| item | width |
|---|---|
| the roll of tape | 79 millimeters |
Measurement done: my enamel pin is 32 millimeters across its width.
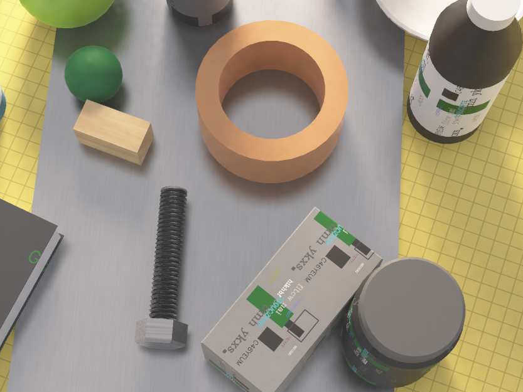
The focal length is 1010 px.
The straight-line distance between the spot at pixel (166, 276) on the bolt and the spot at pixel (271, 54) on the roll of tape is 138 millimeters.
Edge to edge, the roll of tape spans 79 millimeters.
